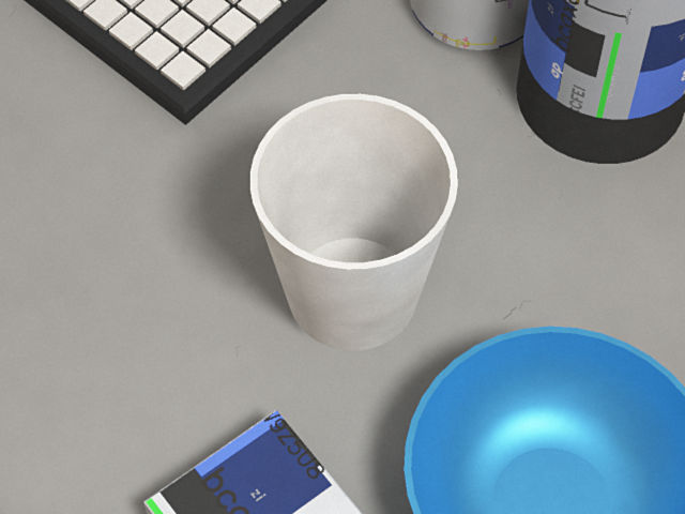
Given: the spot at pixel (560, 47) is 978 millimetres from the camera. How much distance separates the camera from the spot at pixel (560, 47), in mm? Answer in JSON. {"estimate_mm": 978}
